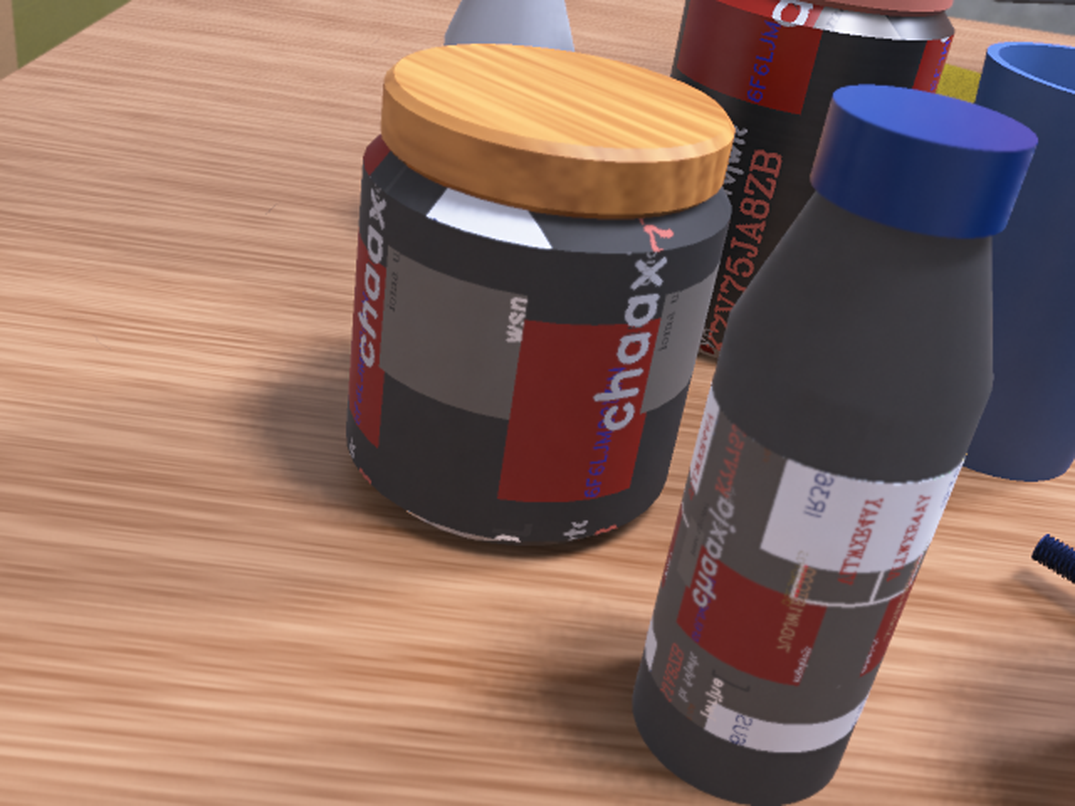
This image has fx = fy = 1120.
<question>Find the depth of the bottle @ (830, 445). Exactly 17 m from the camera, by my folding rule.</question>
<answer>I think there's been a mix-up: it looks like 17.1 cm, not 17 m.</answer>
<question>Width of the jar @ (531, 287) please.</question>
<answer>8.1 cm.</answer>
